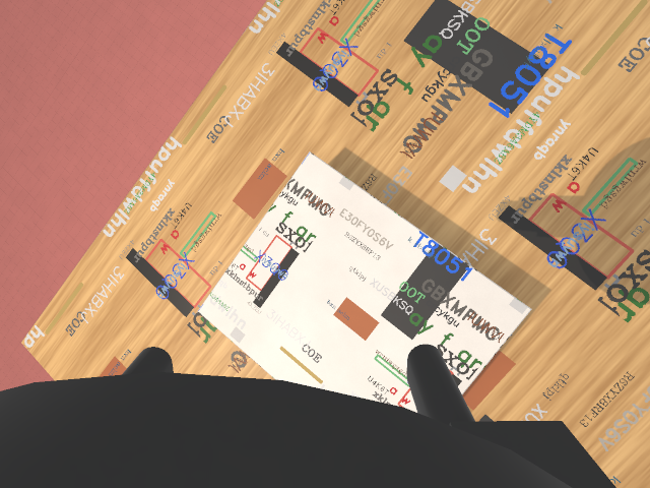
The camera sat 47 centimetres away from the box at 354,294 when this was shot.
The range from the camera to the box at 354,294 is 47 centimetres.
